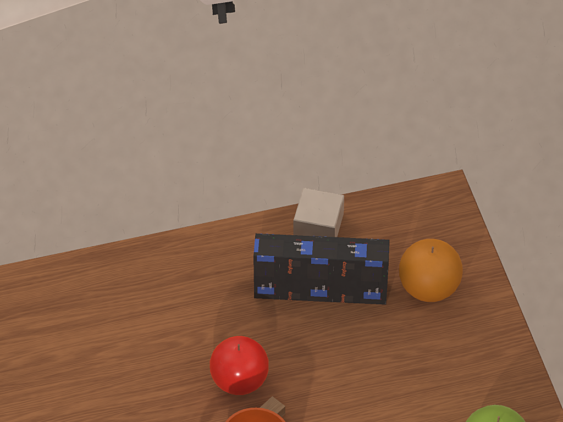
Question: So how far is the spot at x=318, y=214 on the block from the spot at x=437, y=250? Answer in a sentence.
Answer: A string stretched from the spot at x=318, y=214 on the block to the spot at x=437, y=250 would measure 0.17 meters.

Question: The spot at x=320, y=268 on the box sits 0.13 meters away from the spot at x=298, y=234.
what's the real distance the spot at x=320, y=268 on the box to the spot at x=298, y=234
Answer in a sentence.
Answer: Measured in 3D, the distance from the spot at x=320, y=268 on the box to the spot at x=298, y=234 is 0.13 meters.

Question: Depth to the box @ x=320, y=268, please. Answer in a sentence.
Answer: In camera coordinates, the box @ x=320, y=268 has a depth of 3.01 meters.

